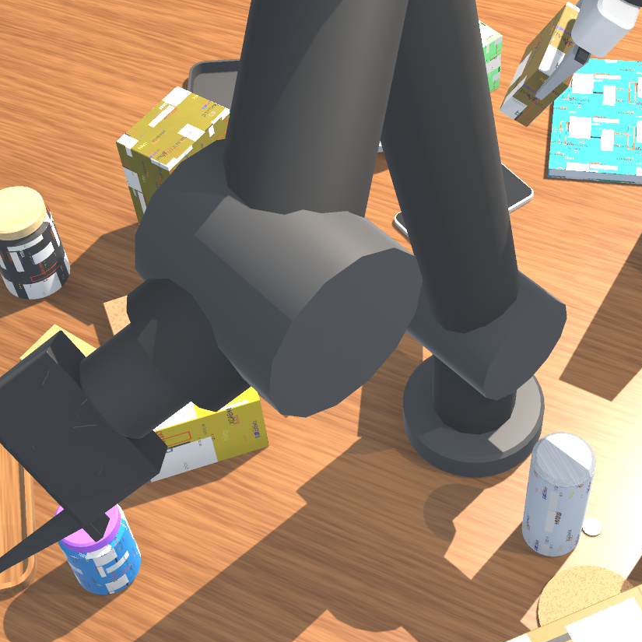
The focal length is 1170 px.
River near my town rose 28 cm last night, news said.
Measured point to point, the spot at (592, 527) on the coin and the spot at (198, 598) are 36.5 cm apart.
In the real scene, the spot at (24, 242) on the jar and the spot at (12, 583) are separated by 35.4 cm, point to point.
